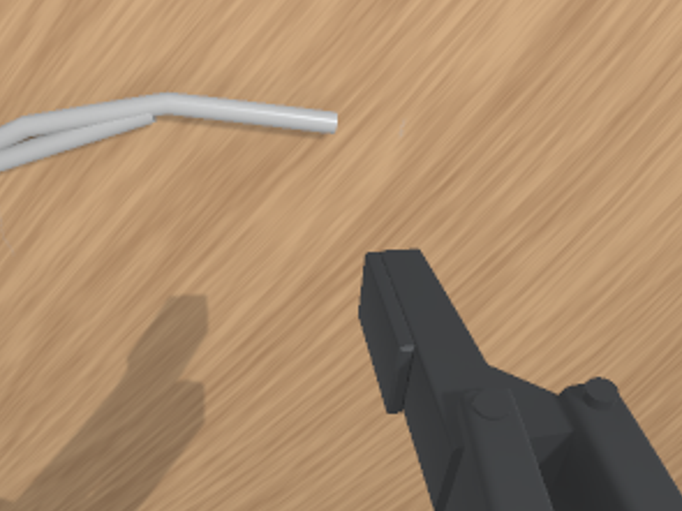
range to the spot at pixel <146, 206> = 18 centimetres
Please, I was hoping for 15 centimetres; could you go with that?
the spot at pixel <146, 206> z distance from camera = 18 centimetres
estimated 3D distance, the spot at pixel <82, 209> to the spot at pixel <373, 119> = 8 centimetres
